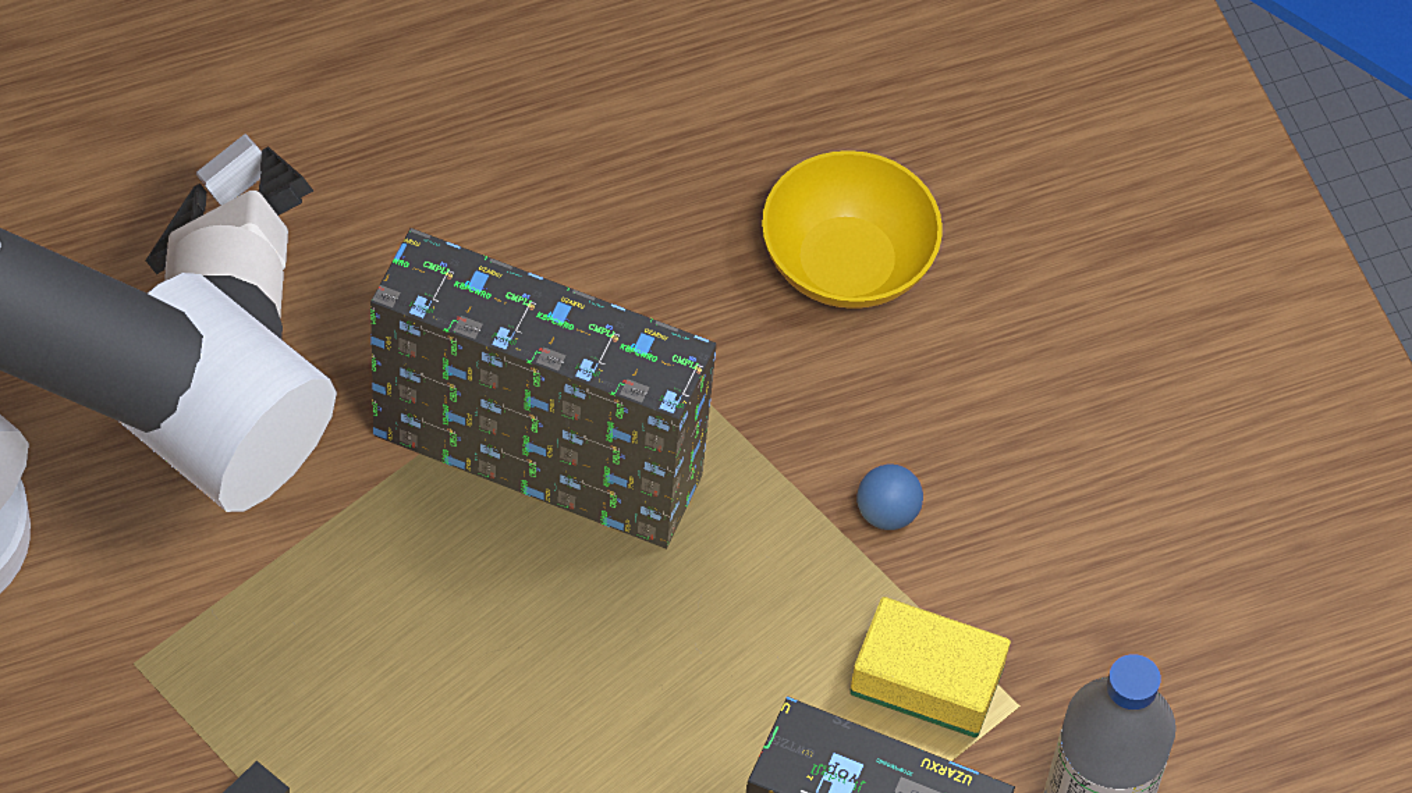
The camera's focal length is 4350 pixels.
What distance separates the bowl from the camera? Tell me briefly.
Approximately 9.6 ft.
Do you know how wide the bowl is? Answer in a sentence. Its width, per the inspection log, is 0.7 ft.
The stated value is 0.7 ft.
